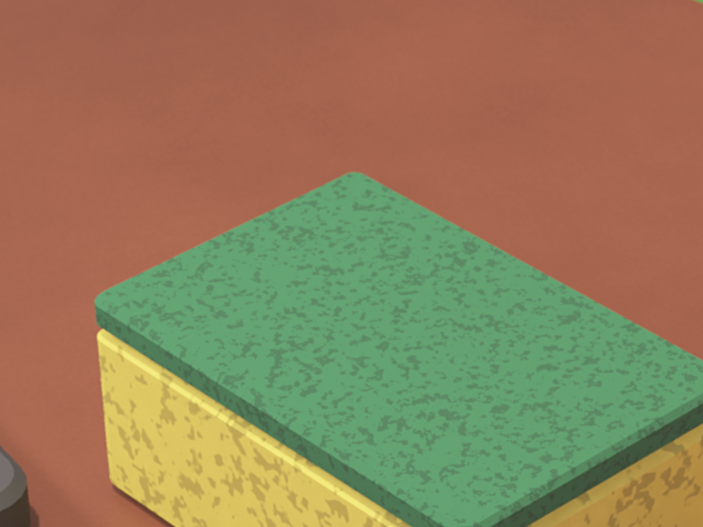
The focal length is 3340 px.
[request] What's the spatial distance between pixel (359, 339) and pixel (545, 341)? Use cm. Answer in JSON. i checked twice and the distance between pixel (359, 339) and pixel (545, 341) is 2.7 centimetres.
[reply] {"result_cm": 2.7}
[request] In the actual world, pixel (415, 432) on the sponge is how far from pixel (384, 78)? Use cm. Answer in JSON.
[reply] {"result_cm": 16.8}
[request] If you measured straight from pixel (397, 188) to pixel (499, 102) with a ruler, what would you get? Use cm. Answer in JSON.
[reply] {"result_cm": 3.5}
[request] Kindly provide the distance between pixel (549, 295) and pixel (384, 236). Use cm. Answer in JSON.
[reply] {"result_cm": 3}
